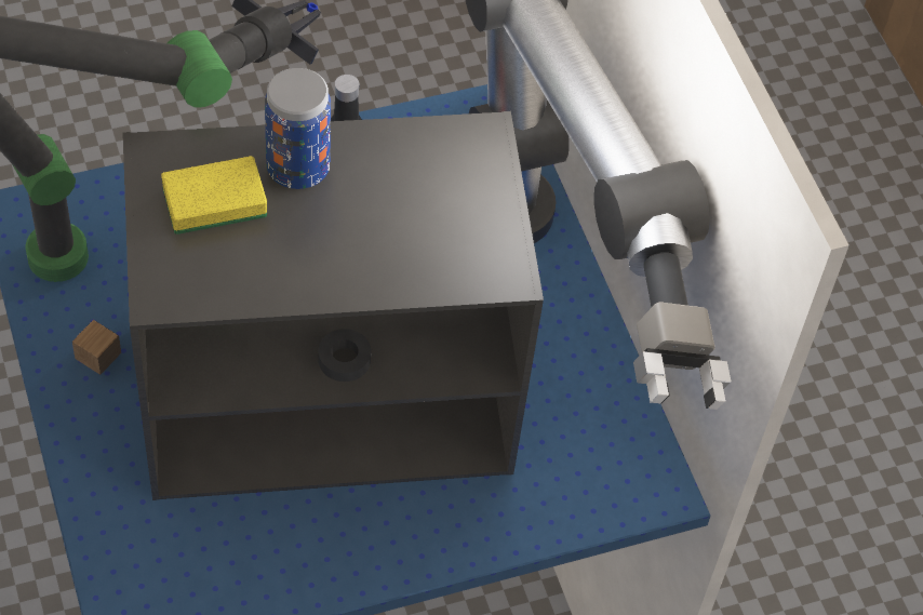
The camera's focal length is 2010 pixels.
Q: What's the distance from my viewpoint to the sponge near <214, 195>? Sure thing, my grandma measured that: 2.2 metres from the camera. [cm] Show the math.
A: Distance ≈ 220.0 cm, as given
So the depth is 220.0 cm.
